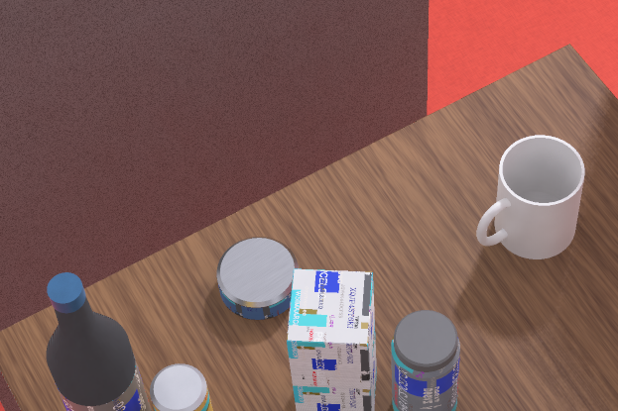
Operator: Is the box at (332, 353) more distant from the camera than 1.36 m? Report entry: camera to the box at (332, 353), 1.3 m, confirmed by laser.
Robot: No
